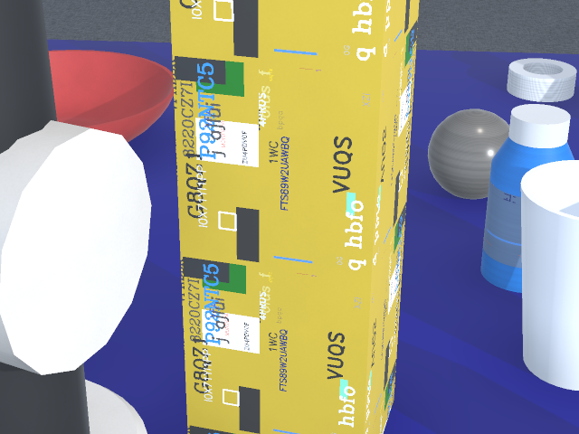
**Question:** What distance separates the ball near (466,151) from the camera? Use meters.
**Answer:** 0.643 metres

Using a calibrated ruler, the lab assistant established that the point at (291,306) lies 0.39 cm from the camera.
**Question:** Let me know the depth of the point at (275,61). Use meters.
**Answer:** 0.35 metres

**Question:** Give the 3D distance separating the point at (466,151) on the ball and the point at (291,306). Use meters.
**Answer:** 0.284 metres

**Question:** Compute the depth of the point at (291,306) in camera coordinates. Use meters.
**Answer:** I think there's been a mix-up: it looks like 0.389 metres, not 0.39 cm.

